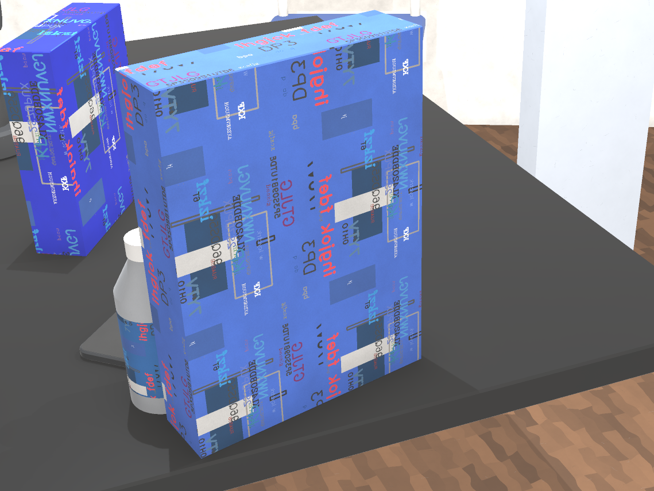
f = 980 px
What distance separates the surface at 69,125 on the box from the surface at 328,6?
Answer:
roughly 233.4 centimeters
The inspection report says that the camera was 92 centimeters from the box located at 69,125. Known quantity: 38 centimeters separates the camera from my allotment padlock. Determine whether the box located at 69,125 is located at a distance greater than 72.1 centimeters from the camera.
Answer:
yes
